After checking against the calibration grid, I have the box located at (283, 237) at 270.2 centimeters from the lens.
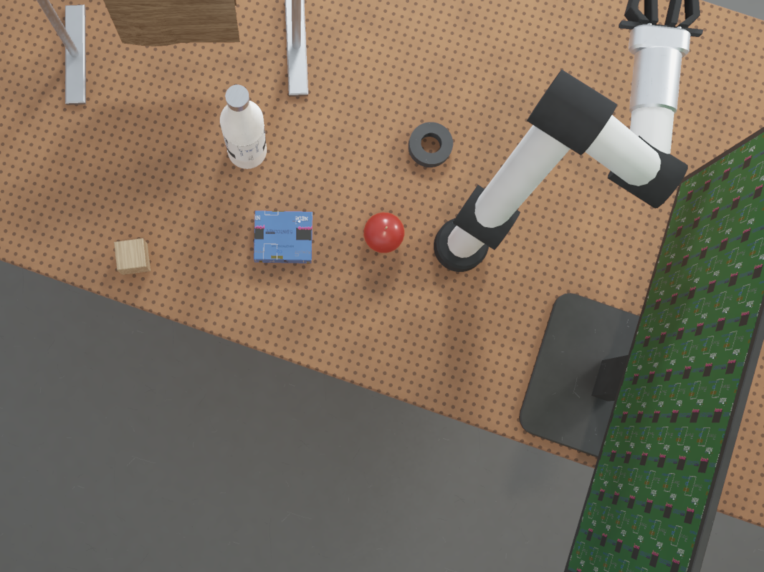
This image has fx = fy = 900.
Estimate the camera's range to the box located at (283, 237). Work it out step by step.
Depth ≈ 270.2 cm (from the question)
There's nothing to calculate: the depth is 270.2 cm.
